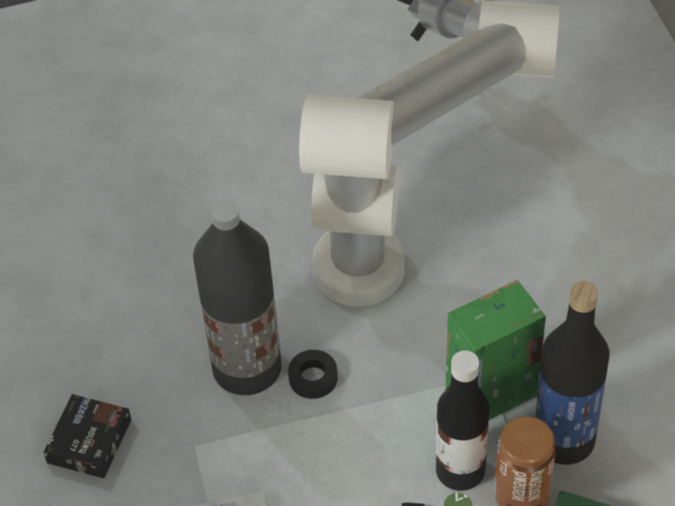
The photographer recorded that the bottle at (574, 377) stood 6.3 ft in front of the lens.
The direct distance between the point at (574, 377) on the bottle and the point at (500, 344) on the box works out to 0.4 ft.
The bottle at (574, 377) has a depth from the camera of 6.3 ft.
